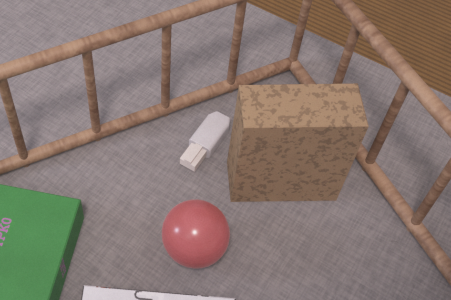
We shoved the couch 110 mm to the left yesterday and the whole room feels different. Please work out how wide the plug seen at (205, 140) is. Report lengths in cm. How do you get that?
Distance ≈ 44.5 cm
Endpoints: (194, 133), (216, 148)
Apparent size = √((216 - 194)² + (148 - 133)²) = 27 px
Focal length ≈ 670 px
Physical size = distance · apparent size / focal length = 44.5 · 27 / 670 = 1.8 cm
